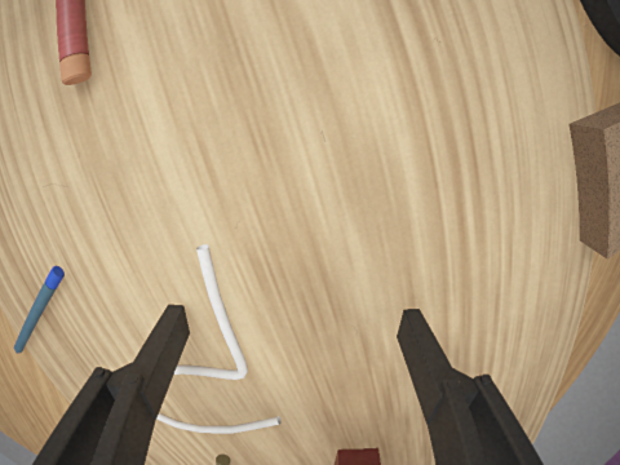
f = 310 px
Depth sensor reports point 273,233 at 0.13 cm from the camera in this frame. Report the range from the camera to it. 0.13 cm can't be right. It looks like about 0.131 meters.
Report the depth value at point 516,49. 0.1 meters
